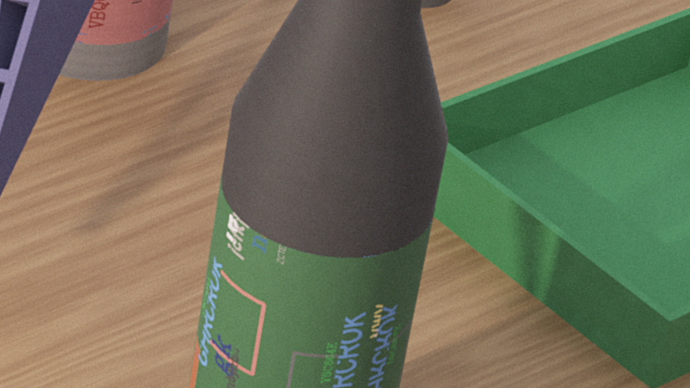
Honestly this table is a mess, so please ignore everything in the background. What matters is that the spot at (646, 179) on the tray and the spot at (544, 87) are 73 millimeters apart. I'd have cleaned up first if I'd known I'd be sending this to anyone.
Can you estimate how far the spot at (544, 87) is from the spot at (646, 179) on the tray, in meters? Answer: 0.073m
